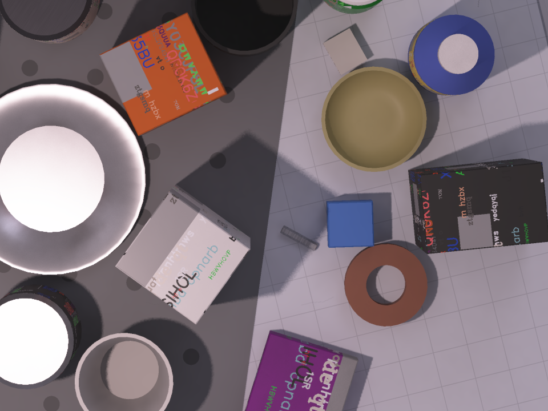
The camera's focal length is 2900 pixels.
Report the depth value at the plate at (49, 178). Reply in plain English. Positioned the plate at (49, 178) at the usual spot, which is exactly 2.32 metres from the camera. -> Depth: 2.32 metres.
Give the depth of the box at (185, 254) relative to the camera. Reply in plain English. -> The depth is 2.14 metres.
